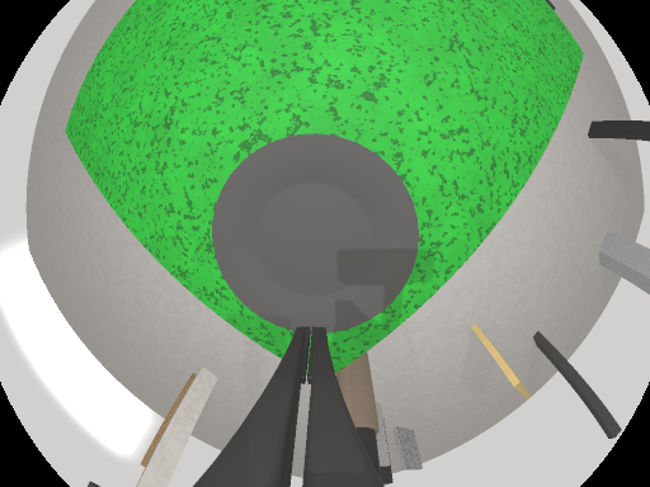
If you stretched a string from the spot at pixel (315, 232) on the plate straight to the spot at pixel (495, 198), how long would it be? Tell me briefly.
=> About 0.223 metres, straight-line.
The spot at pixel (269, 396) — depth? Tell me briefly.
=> Roughly 0.061 metres.
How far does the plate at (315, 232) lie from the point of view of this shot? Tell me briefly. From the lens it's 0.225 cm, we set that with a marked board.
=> I think there's been a mix-up: it looks like 0.225 metres, not 0.225 cm.
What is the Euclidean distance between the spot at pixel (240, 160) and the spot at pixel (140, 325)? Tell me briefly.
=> I get 2.246 metres.
